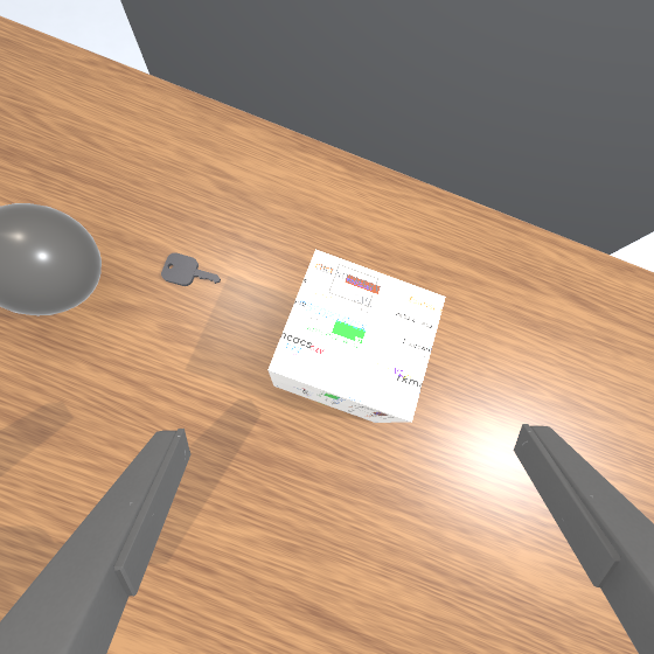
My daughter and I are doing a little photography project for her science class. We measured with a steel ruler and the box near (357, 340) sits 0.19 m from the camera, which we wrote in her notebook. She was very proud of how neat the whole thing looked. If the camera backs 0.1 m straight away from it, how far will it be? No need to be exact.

Going by the figure you gave, it's 0.29 m.

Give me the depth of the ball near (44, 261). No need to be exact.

The camera is 0.21 m from the ball near (44, 261).

